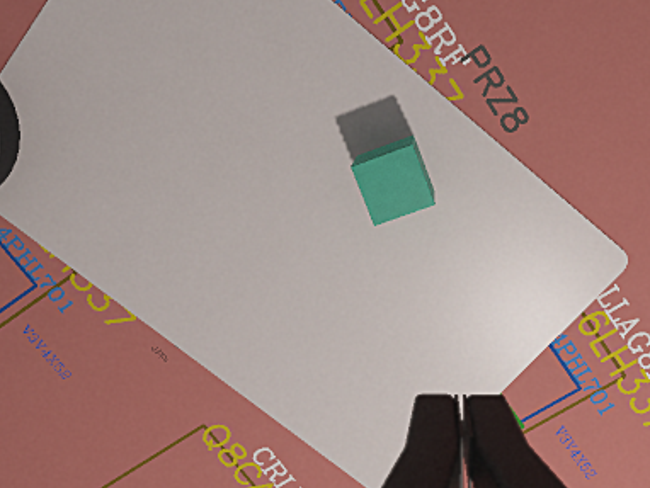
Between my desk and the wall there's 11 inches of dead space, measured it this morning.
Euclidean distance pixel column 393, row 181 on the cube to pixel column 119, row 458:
10.3 inches
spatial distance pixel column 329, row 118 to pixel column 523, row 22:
4.5 inches
